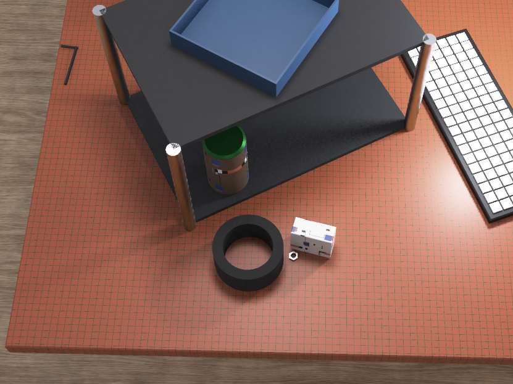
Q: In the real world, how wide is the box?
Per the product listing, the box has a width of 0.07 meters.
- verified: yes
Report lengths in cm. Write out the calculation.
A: Actual span = 7.0 cm, as given
No estimate is needed, so the answer is 7.0 cm.
